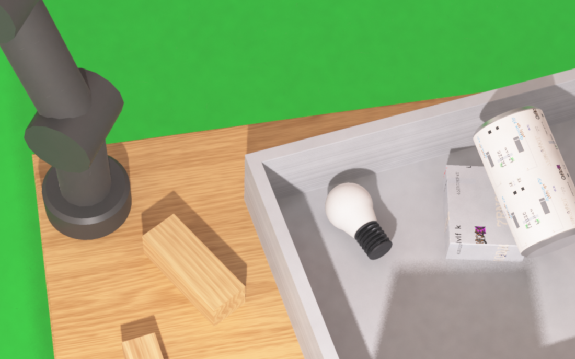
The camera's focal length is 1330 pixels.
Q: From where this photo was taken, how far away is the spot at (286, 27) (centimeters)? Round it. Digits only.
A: 245
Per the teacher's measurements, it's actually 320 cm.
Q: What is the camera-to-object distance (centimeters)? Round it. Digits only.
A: 320
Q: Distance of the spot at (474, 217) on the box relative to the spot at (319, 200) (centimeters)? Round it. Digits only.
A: 19
